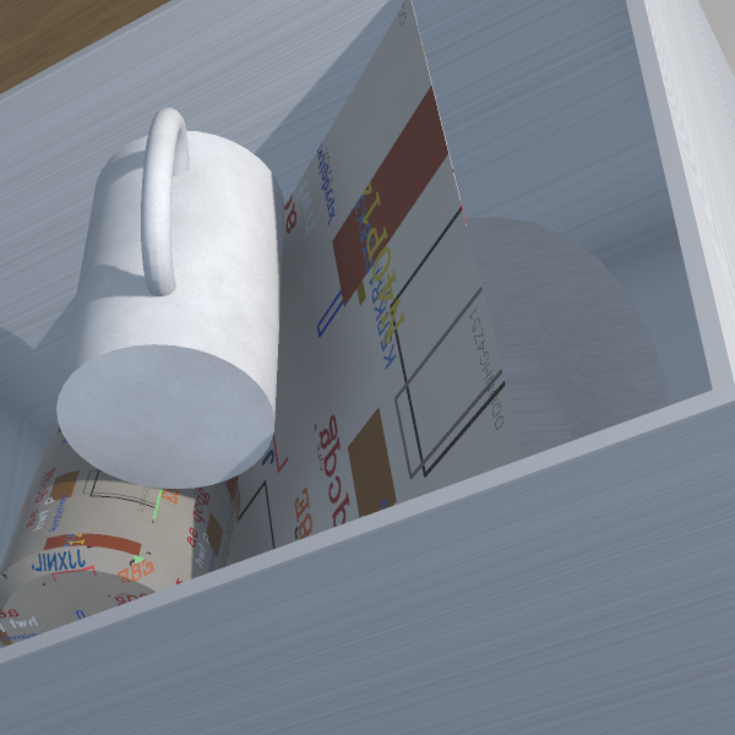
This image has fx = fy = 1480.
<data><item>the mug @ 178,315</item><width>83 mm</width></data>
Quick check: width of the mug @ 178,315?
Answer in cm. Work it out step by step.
Actual span = 8.3 cm, as given
No estimate is needed, so the answer is 8.3 cm.
